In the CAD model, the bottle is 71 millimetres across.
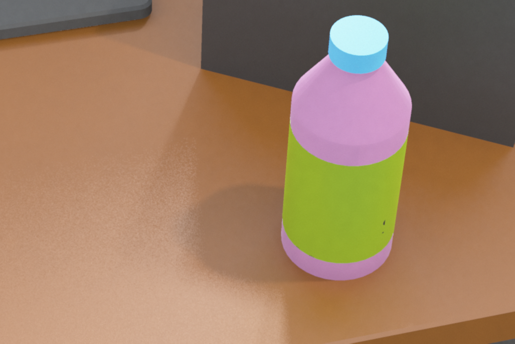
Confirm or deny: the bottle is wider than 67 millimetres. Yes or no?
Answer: yes
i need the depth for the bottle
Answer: 1079 millimetres
